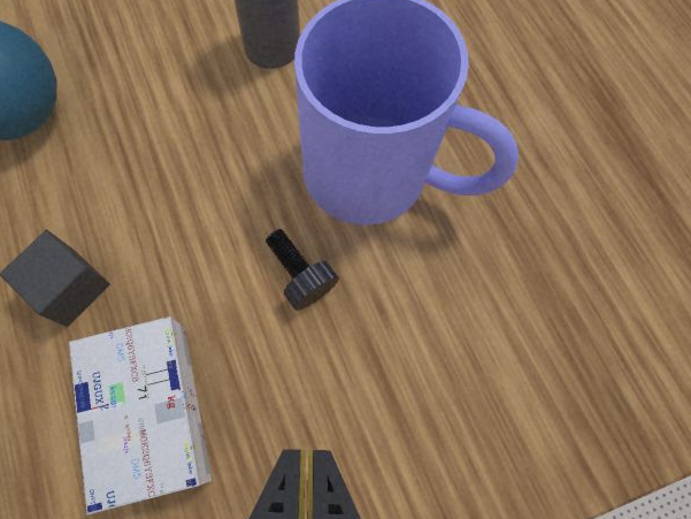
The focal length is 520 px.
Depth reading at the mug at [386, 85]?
About 29.2 centimeters
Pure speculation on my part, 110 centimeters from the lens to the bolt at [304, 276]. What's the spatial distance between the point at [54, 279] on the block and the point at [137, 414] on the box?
About 8.1 centimeters
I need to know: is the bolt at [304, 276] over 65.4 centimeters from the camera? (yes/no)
No
